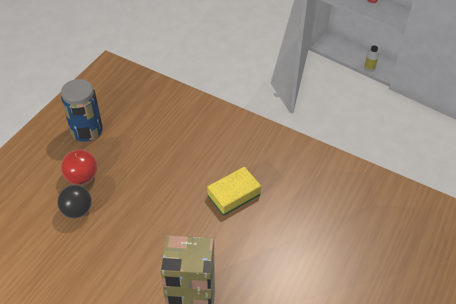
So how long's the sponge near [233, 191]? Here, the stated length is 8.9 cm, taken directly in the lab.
8.9 cm

